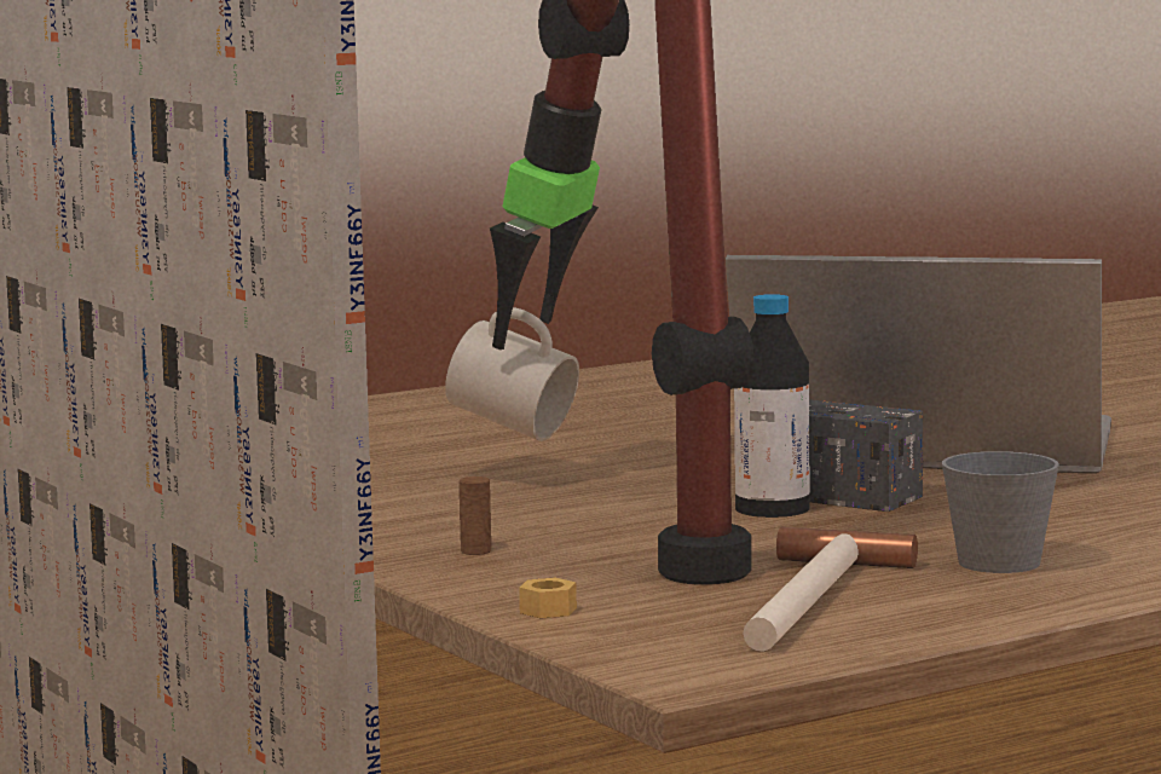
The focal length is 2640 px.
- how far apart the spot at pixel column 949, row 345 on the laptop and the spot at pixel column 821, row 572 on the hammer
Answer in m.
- Looks like 0.46 meters.
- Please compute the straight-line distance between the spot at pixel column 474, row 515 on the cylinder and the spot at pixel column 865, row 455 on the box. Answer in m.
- That's roughly 0.36 meters.
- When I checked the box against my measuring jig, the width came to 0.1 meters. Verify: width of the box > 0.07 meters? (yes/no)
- yes
